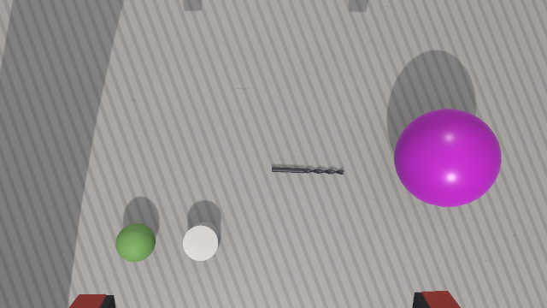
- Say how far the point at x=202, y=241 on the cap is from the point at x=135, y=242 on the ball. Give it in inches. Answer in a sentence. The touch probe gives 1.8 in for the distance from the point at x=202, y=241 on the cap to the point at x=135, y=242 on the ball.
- The point at x=202, y=241 on the cap and the point at x=135, y=242 on the ball are 1.8 in apart.
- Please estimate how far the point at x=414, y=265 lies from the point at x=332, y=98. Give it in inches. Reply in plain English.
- Straight-line distance, the point at x=414, y=265 to the point at x=332, y=98: 5.7 in.
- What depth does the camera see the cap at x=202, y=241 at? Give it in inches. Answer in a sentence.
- Measured from the camera, the cap at x=202, y=241 is 11.2 in away.
